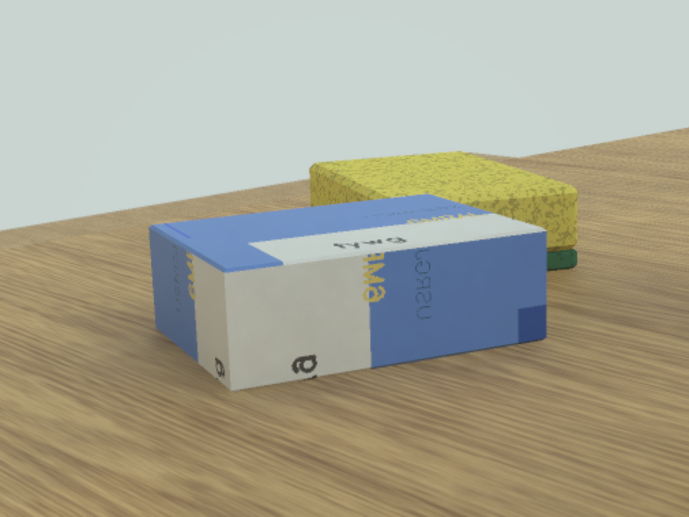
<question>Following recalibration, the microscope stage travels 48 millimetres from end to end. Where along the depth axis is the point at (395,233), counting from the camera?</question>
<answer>About 318 millimetres</answer>
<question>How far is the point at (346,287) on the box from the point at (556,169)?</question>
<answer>About 323 millimetres</answer>
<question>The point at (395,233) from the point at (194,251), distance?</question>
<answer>About 51 millimetres</answer>
